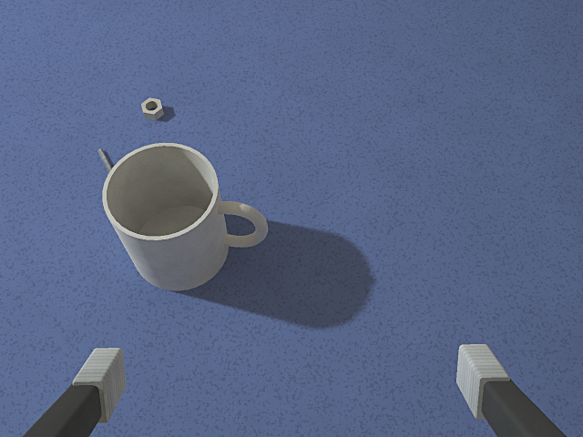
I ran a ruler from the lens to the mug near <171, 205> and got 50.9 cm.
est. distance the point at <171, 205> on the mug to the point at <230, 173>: 6.5 cm.
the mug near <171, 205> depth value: 50.9 cm.
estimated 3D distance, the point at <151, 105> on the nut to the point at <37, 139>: 11.5 cm.
